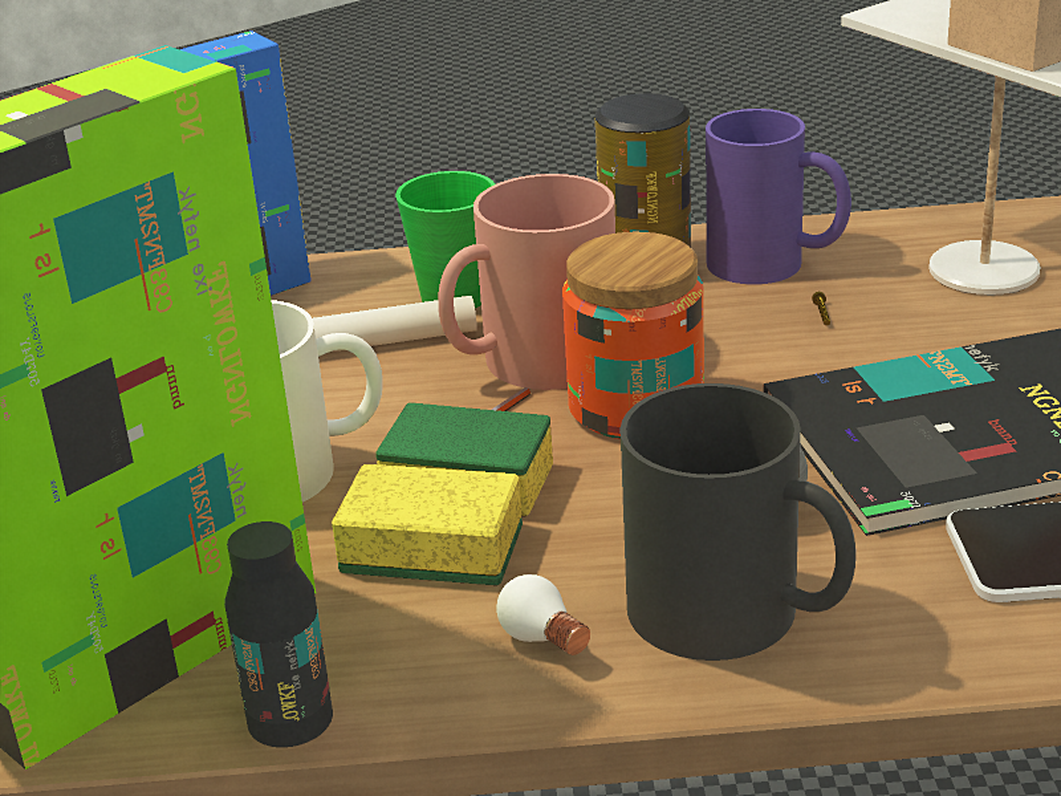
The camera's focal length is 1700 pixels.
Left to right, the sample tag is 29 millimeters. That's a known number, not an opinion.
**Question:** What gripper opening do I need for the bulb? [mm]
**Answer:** around 29 millimeters

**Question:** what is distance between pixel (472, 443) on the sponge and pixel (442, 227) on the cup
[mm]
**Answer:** around 226 millimeters

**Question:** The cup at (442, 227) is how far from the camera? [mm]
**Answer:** around 1154 millimeters

